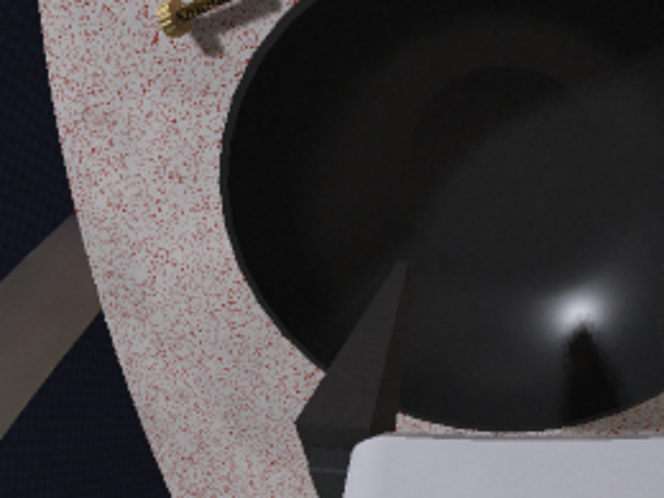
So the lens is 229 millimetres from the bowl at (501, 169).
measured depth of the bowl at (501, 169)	229 millimetres.
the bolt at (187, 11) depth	224 millimetres.
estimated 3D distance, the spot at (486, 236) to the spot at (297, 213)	73 millimetres.
